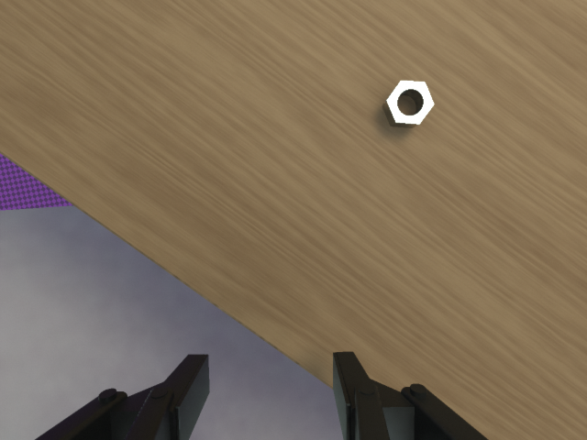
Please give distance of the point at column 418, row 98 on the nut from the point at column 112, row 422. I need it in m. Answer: The distance is about 0.152 m.
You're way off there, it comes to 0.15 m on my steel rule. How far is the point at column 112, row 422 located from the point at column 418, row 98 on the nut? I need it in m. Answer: That's given as 0.15 m.
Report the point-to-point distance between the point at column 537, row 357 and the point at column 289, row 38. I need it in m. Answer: I get 0.175 m.
